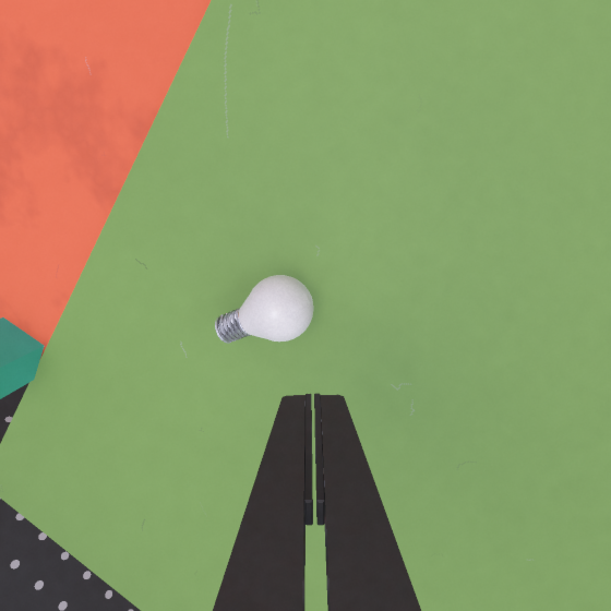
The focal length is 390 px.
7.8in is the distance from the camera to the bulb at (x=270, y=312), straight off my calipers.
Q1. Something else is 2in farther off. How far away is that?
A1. 9.8in

